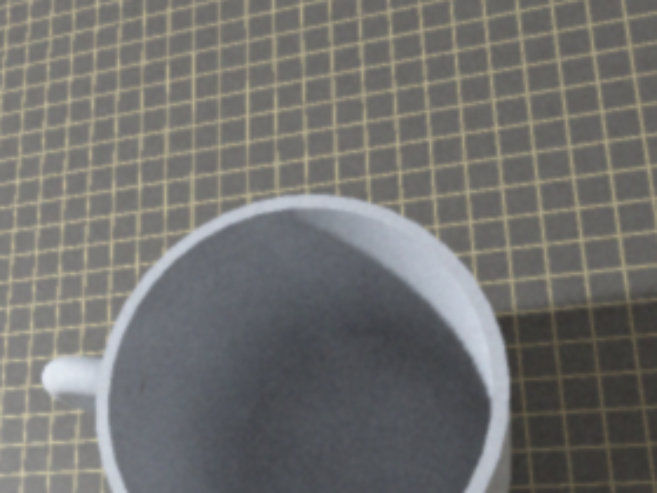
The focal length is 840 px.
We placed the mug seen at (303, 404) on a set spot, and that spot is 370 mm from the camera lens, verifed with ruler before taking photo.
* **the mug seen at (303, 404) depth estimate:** 370 mm
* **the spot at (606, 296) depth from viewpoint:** 369 mm
